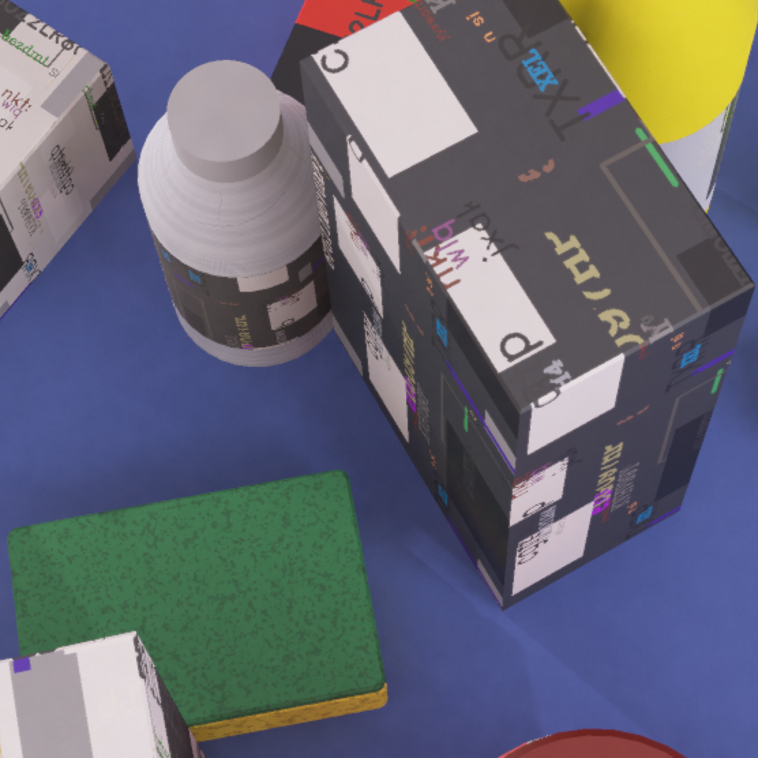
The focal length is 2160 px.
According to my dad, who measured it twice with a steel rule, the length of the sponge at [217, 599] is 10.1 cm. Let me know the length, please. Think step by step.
Actual size ≈ 10.1 cm (as stated)
There's nothing to calculate: the length is 10.1 cm.
